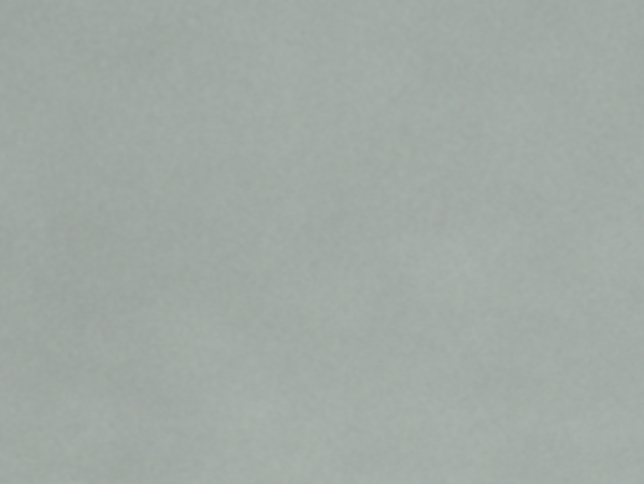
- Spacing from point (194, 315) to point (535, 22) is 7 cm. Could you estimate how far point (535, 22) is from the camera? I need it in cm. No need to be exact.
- The depth is 19 cm.
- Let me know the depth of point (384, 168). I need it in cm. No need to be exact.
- The camera is 21 cm from point (384, 168).
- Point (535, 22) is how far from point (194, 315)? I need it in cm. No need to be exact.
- No need to estimate: it's 7 cm.
